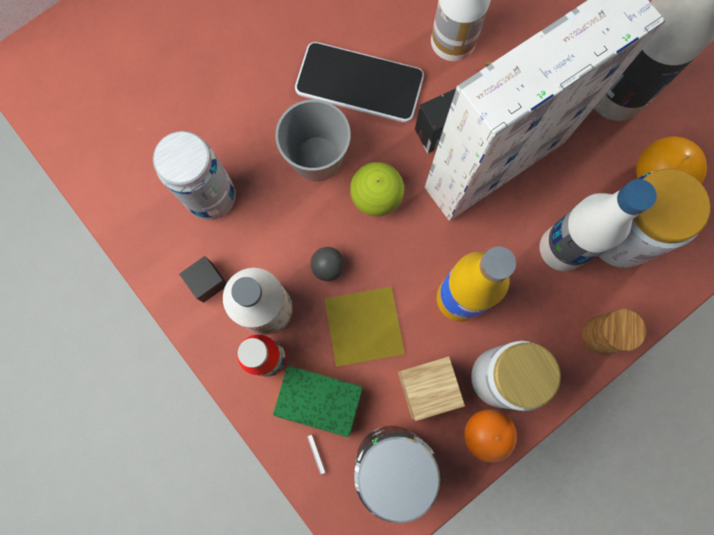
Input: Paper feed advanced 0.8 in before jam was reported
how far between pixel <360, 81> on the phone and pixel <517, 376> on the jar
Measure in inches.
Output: 17.2 in.
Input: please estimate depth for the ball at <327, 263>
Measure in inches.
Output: 30.7 in.
